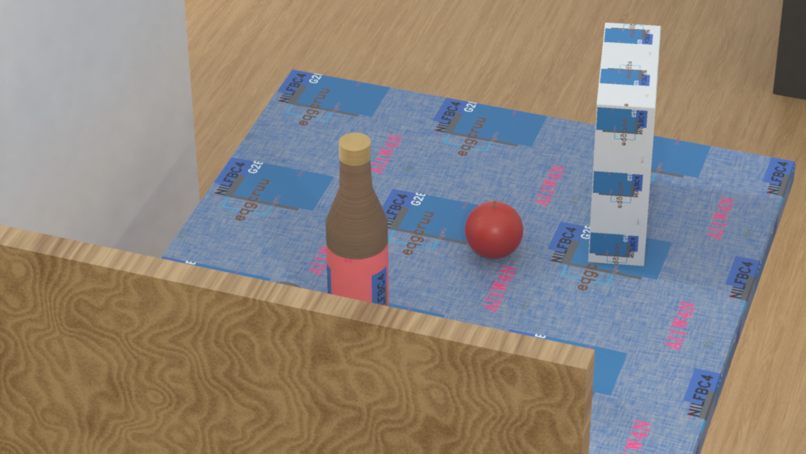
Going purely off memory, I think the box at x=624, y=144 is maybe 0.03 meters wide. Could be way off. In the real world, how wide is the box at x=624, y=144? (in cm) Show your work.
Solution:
Depth ~ 222.2 cm
Endpoints: (594, 141), (652, 146)
Size in pixels = sqrt((652 - 594)**2 + (146 - 141)**2) = 58 px
Focal length ~ 2230 px
Actual size = depth * size in pixels / focal length = 222.2 * 58 / 2230 = 5.8 cm
